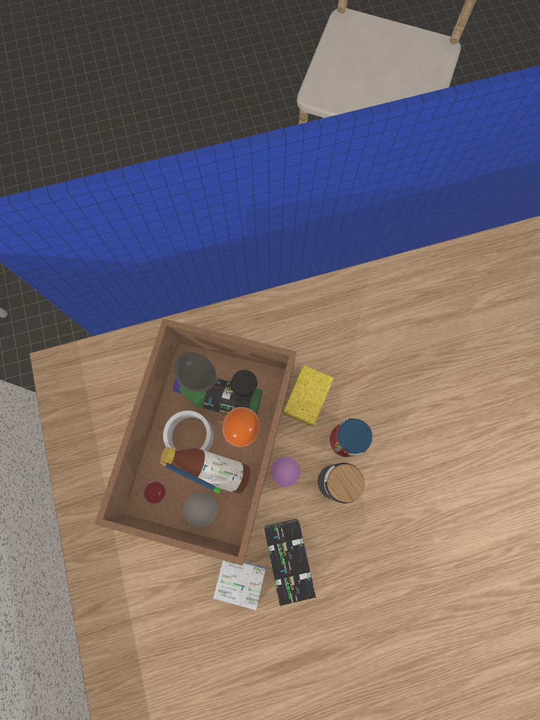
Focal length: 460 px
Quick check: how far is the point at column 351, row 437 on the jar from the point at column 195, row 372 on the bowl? From the point at column 351, row 437 on the jar to the point at column 195, row 372 on the bowl it is 12.6 inches.
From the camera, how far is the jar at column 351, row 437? The z-distance from the camera to the jar at column 351, row 437 is 32.6 inches.
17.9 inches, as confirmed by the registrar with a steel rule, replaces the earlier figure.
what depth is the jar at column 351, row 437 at The range from the camera to the jar at column 351, row 437 is 17.9 inches.
